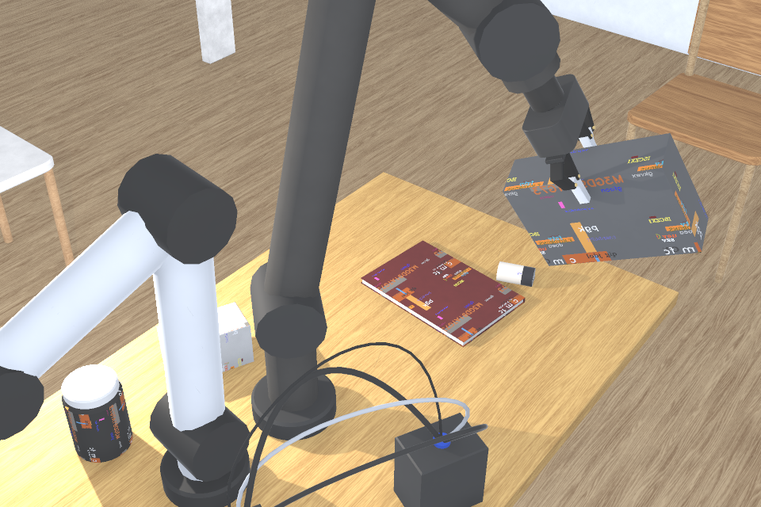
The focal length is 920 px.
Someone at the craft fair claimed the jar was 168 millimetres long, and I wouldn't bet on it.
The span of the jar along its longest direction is 132 millimetres.
